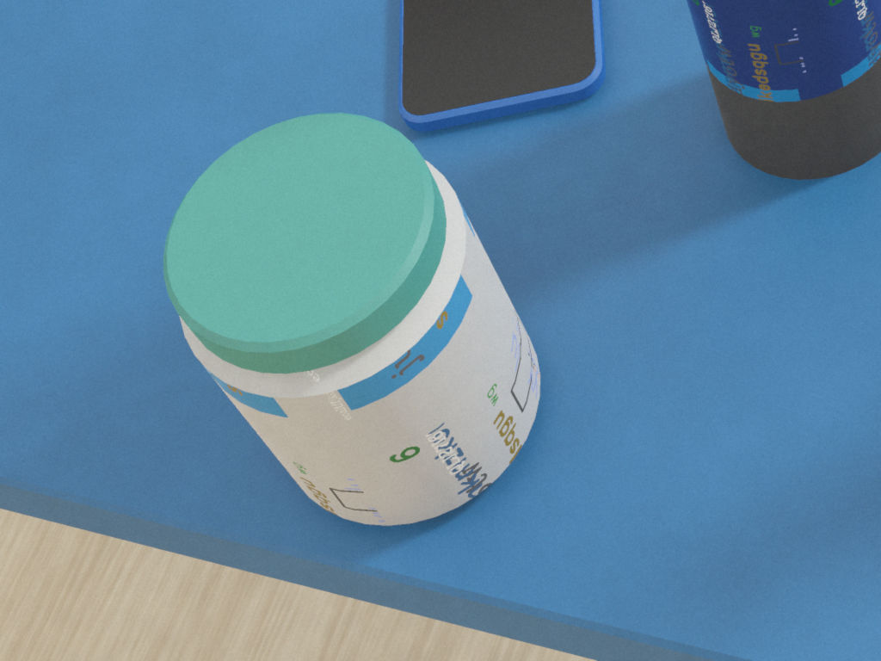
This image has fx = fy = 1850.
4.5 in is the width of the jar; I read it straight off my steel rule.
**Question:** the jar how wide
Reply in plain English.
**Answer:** 4.5 in

